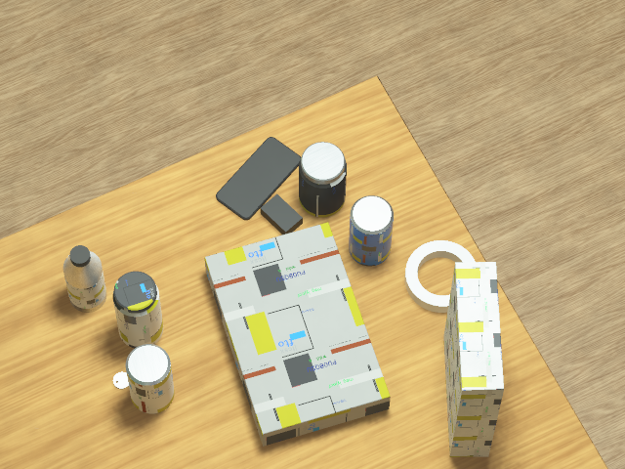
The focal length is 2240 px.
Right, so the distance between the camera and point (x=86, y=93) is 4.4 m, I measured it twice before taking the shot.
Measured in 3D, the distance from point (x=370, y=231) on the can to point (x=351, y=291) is 0.1 m.
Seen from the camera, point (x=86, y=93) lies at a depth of 4.4 m.
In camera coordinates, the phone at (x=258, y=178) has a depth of 3.5 m.
